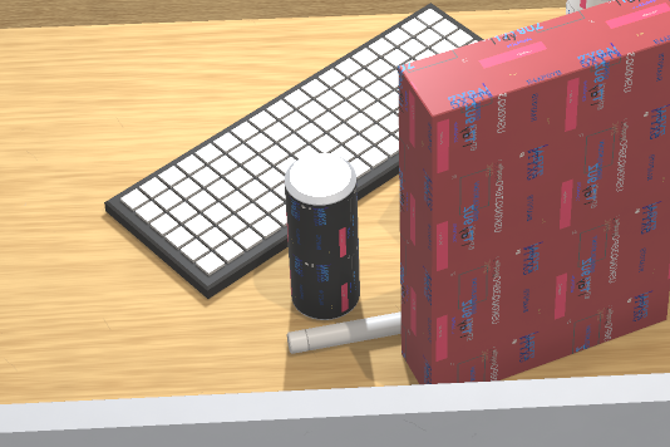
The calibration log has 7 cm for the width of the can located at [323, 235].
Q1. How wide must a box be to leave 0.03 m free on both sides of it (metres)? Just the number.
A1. 0.13

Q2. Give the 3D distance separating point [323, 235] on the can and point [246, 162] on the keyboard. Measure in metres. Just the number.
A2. 0.26

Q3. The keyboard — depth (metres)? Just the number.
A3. 2.48

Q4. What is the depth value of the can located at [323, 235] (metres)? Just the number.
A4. 2.24

